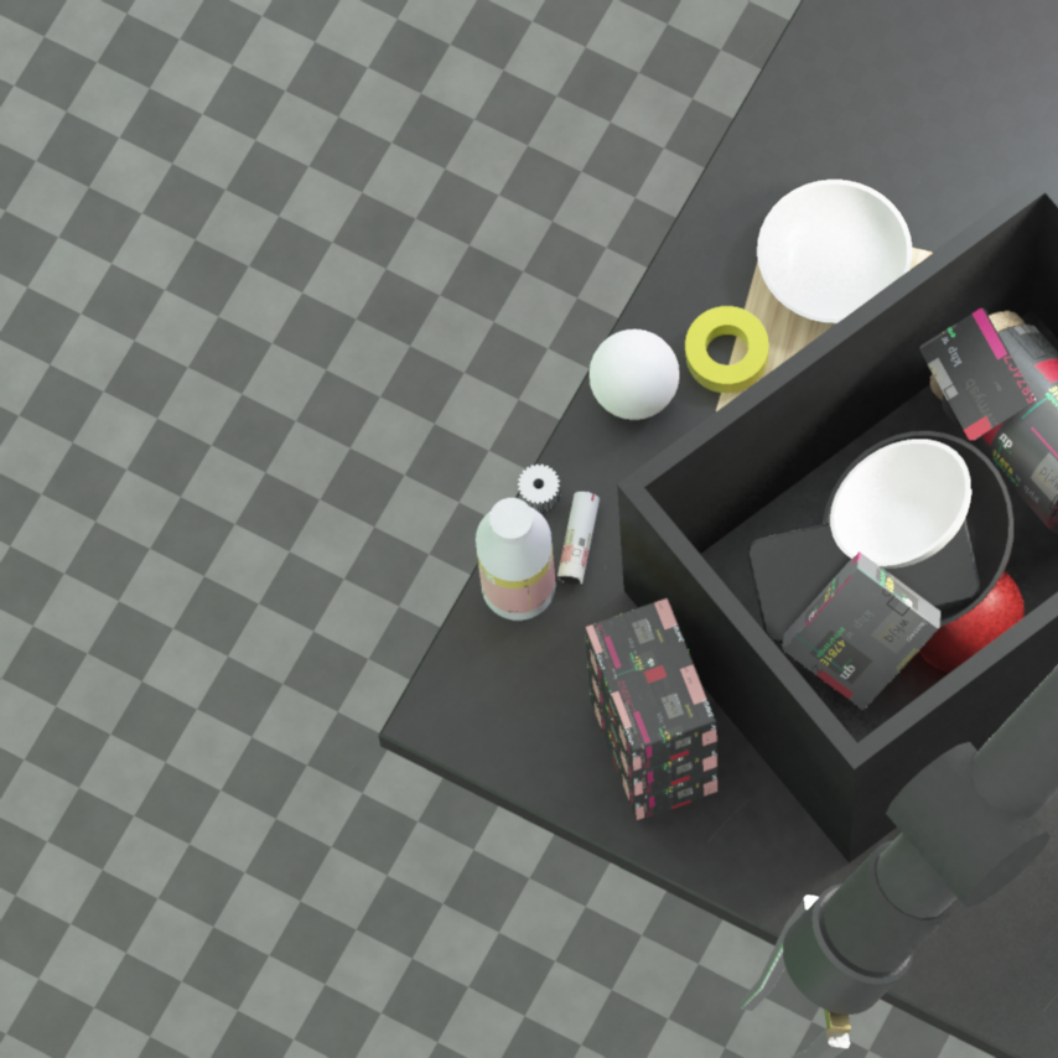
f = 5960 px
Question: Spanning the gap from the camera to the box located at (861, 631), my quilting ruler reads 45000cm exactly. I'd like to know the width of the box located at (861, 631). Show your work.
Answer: 45000cm can't be right, so I'll go by the picture.
Distance from the camera ~ 408.4 cm
Opposite edges: (819, 677), (903, 584)
Size in the image = sqrt((903 - 819)**2 + (677 - 584)**2) = 125 px
Real size = distance from the camera * size in the image / focal length = 408.4 * 125 / 5960 = 8.6 cm
